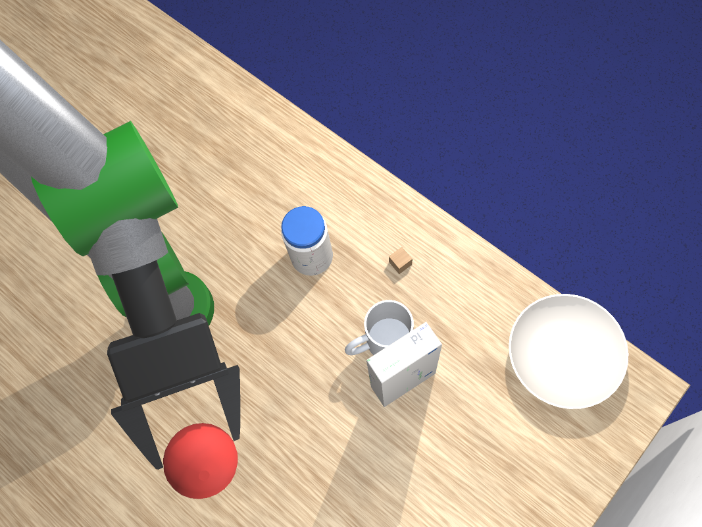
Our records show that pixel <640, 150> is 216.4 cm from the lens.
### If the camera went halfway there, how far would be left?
That comes to 108.2 cm.

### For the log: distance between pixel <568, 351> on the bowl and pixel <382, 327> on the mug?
Straight line: 29.1 cm.

